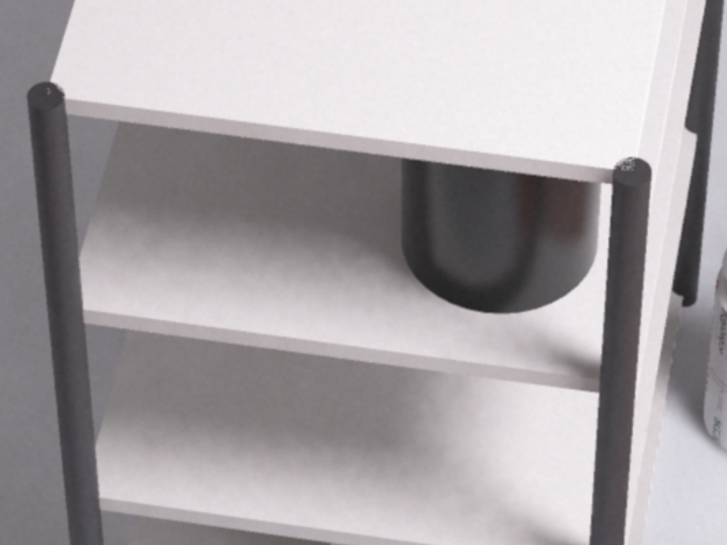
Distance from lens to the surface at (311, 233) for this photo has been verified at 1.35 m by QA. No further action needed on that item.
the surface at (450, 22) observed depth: 1.27 m
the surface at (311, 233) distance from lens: 1.35 m
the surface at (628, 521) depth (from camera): 1.52 m
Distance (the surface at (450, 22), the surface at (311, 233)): 0.11 m
